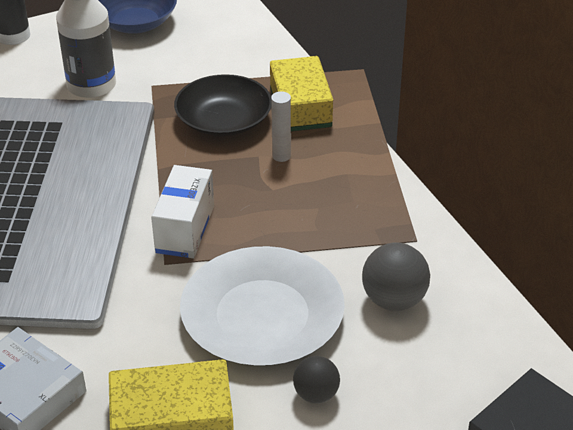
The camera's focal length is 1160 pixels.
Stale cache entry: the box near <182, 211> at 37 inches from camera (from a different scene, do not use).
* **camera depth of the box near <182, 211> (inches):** 46.5
